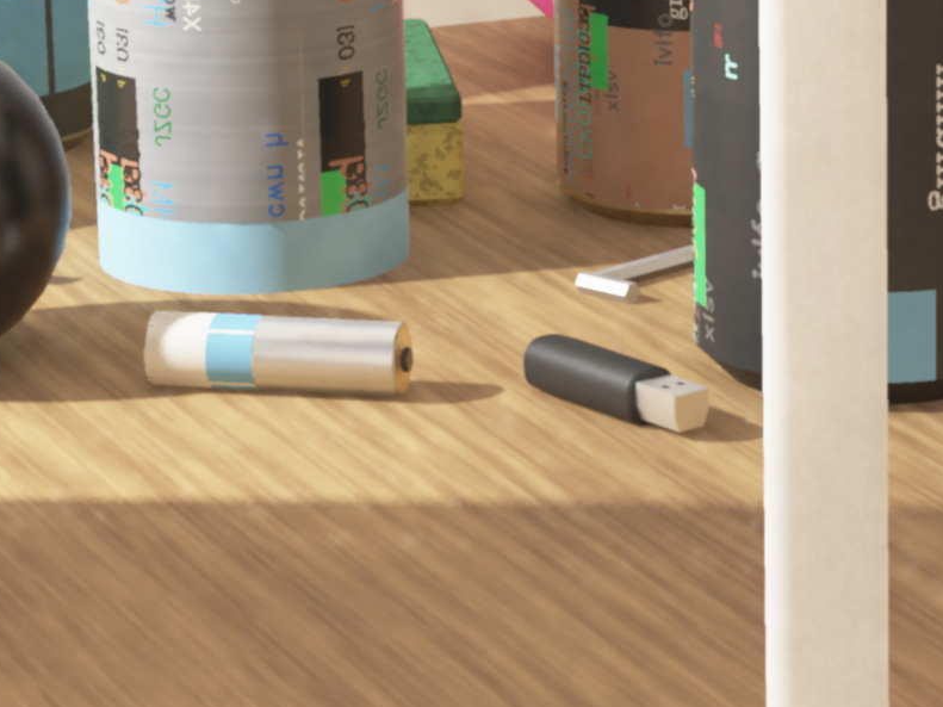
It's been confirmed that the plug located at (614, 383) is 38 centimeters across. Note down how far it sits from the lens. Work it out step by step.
38 centimeters can't be right, so I'll go by the picture.
Actual size ≈ 1.1 cm
Endpoints: (605, 413), (625, 355)
Size in the image = sqrt((625 - 605)^2 + (413 - 355)^2) = 61 px
Focal length ≈ 5310 px
Depth = focal length * actual size / size in the image = 5310 * 1.1 / 61 = 95.8 cm
